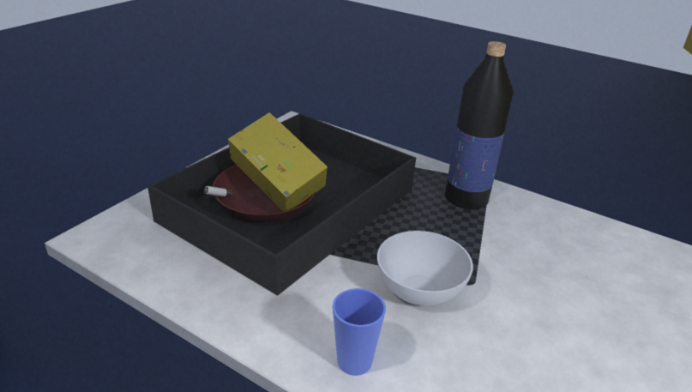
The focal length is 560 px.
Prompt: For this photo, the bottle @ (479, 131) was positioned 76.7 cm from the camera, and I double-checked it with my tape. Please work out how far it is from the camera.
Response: 76.7 cm

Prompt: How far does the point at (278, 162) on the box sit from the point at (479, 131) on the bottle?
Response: 27.9 cm

